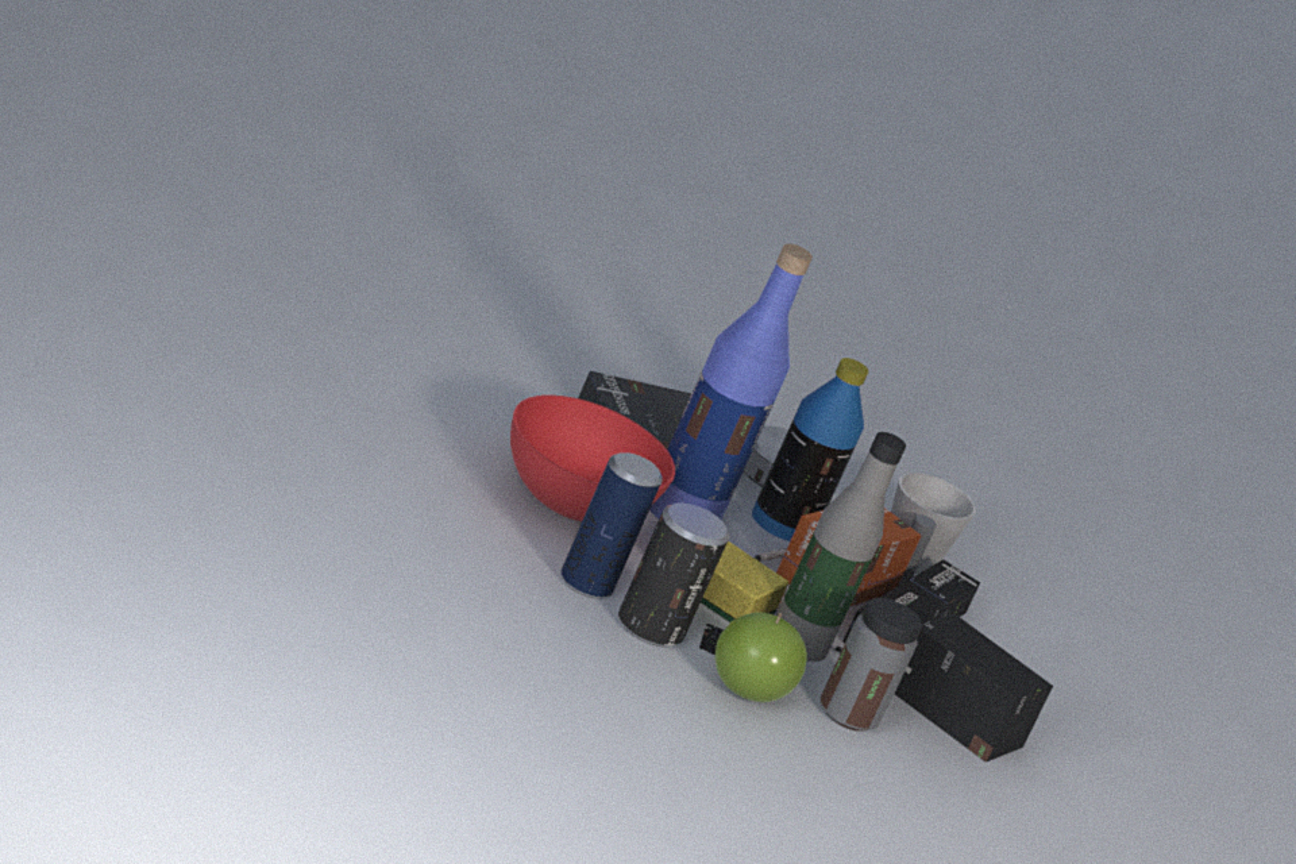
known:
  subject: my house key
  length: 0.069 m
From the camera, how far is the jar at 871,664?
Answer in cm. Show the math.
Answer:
Actual size ~ 12.5 cm
Endpoints: (842, 726), (899, 604)
Size in the image = sqrt((899 - 842)**2 + (726 - 604)**2) = 135 px
Focal length ~ 5000 px
Distance = focal length * actual size / size in the image = 5000 * 12.5 / 135 = 463.0 cm
